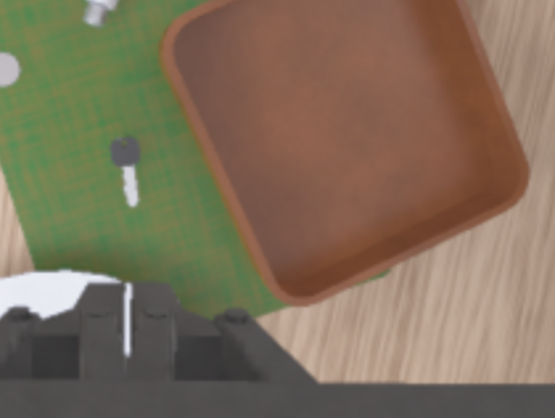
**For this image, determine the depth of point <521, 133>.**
46.7 cm

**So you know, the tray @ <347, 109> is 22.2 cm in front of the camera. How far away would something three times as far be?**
66.6 cm

